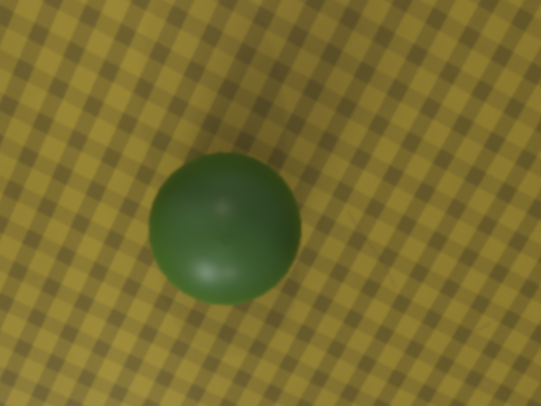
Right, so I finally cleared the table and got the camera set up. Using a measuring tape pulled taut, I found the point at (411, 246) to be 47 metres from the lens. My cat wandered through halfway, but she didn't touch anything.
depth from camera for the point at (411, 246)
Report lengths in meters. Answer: It looks closer to 0.309 metres, so I'd double-check that 47 metres.
